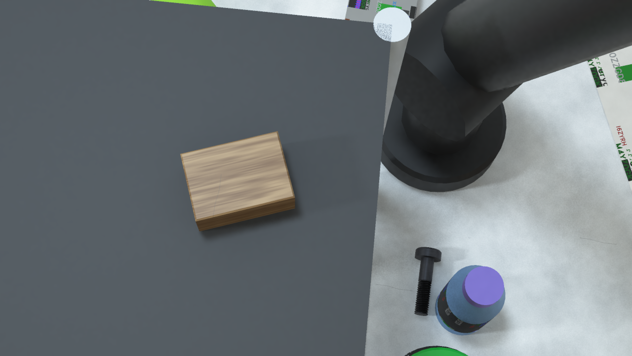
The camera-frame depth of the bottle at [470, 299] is 0.739 m.
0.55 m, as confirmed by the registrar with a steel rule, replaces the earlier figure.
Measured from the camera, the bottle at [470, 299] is 0.55 m away.
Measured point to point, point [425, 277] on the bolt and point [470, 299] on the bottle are 0.071 m apart.
